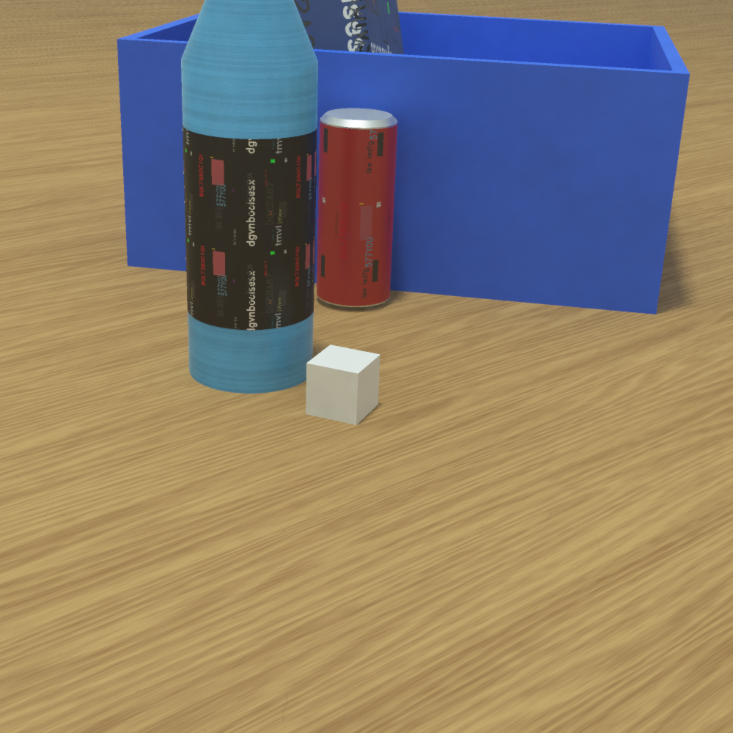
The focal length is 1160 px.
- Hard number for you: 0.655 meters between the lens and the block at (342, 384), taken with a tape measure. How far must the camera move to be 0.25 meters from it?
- 0.405 meters
